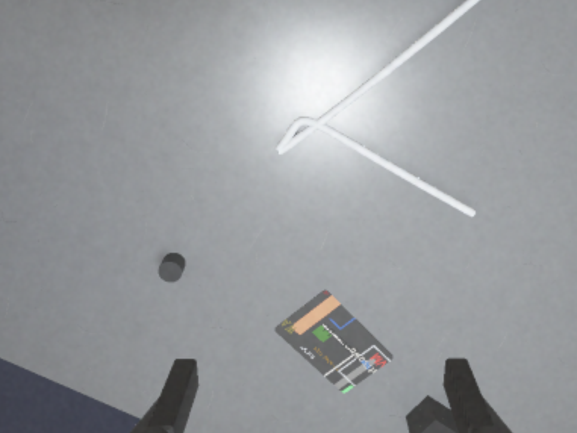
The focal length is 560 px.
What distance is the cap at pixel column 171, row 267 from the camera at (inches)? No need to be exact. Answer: The cap at pixel column 171, row 267 sits about 16 in away.
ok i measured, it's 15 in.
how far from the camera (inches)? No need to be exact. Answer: That's 15 in.
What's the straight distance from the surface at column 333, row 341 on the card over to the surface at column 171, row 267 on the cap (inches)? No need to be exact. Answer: Straight line: 5 in.
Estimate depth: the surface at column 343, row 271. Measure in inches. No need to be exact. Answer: Depth: 16 in.
